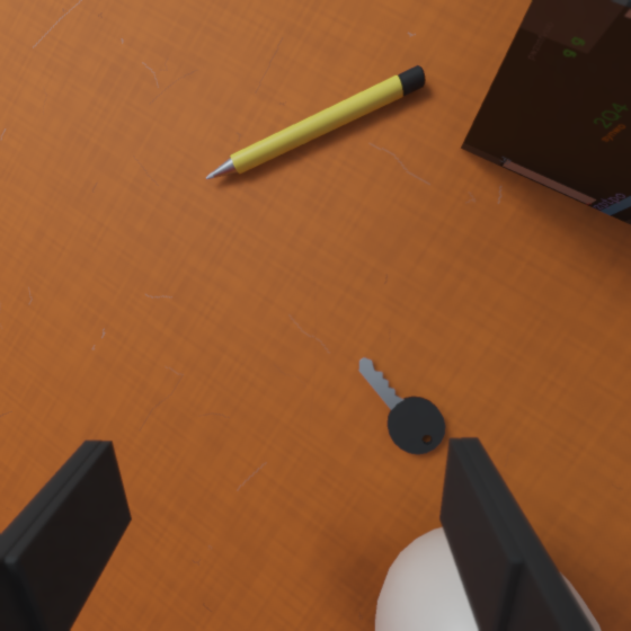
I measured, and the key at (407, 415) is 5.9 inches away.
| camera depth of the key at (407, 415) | 5.9 inches |
